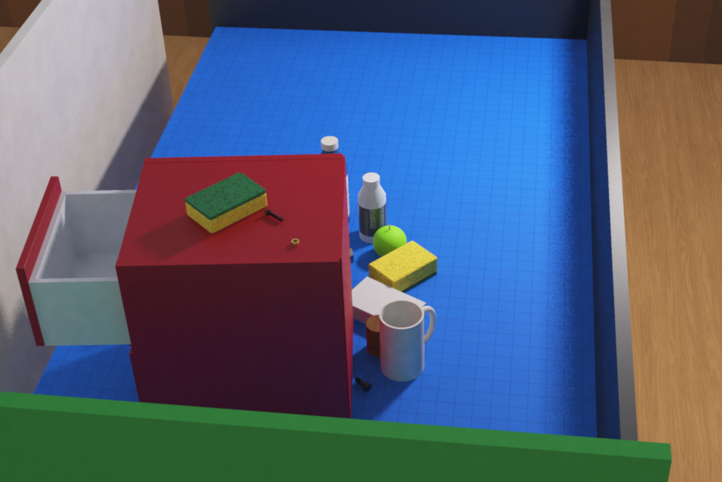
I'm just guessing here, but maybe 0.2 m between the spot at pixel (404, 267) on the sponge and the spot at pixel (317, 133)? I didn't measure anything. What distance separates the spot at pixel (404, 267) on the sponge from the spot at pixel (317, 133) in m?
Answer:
0.5
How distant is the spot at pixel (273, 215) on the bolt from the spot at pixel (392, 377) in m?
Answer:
0.4
